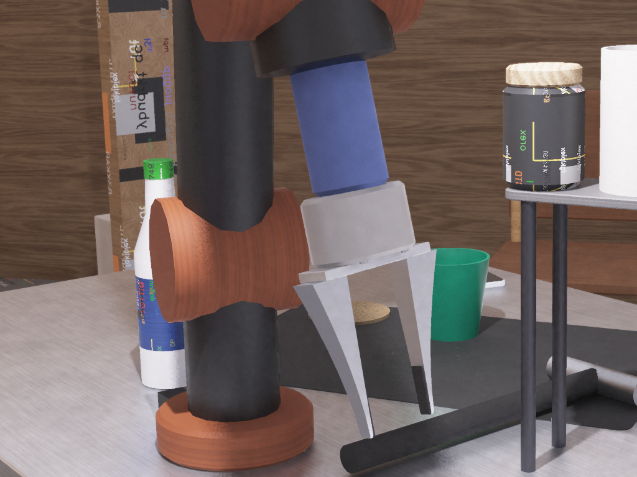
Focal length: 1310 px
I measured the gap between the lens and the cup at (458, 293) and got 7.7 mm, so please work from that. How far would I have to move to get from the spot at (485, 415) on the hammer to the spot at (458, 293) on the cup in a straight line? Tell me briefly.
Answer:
Roughly 289 mm in a straight line.
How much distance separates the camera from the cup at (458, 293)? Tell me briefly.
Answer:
About 1447 mm, going by the photo. Is 7.7 mm a typo?
